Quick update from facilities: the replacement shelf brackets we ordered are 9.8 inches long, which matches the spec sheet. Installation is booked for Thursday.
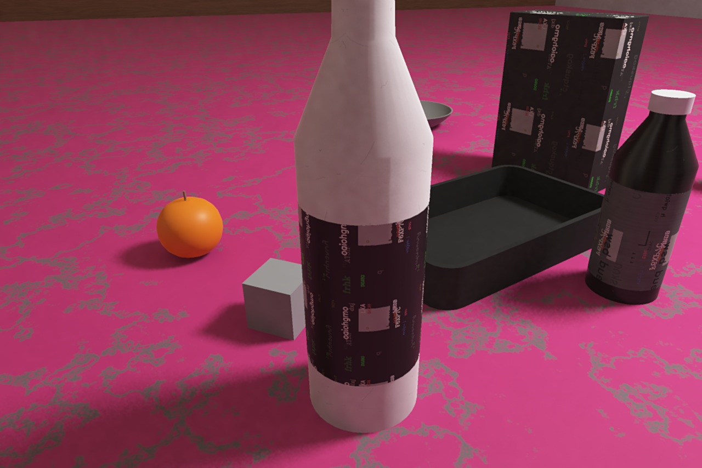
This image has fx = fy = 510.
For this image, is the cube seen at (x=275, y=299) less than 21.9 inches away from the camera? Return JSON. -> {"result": true}
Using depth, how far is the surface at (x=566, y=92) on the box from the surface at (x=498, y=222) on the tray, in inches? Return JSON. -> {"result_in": 7.9}
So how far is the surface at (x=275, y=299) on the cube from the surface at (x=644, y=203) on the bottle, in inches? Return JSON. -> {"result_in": 12.1}
